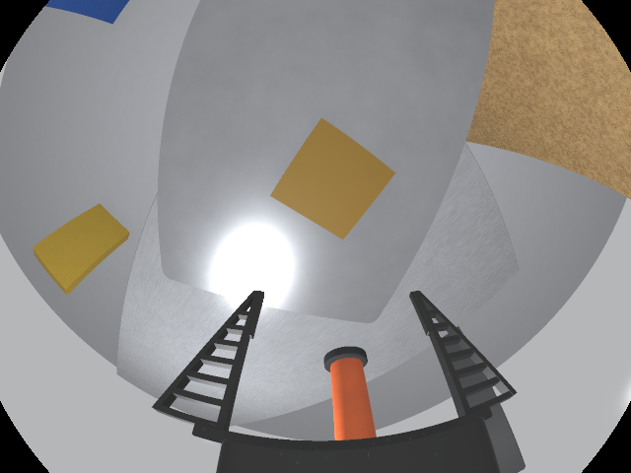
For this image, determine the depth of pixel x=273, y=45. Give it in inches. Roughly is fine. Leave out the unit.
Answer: 7
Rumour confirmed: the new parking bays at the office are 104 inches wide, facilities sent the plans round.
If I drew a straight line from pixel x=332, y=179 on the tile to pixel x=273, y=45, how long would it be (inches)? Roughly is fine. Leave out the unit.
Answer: 7
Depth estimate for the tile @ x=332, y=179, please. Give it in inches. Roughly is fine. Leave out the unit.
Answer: 10
